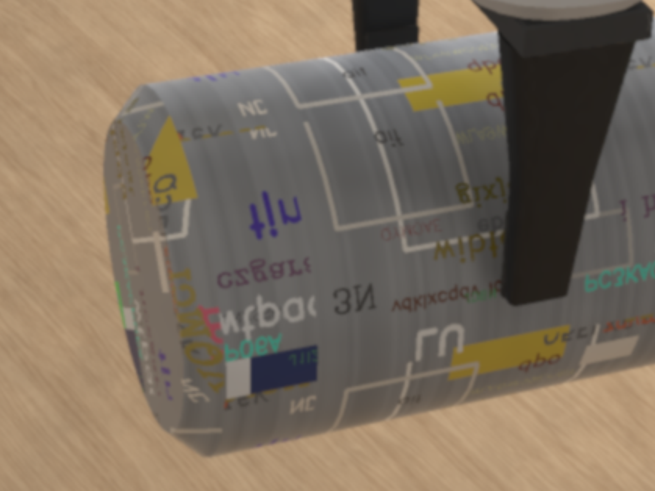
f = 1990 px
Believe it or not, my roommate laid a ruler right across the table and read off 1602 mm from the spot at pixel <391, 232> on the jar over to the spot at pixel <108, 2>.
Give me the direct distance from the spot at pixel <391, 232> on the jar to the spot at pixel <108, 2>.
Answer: According to the information above, 1602 mm.
